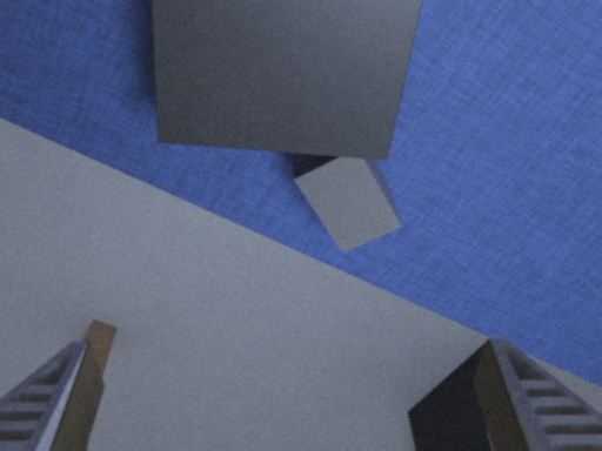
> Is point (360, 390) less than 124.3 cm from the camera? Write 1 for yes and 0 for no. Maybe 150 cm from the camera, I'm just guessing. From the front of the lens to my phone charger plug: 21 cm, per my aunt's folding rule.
0
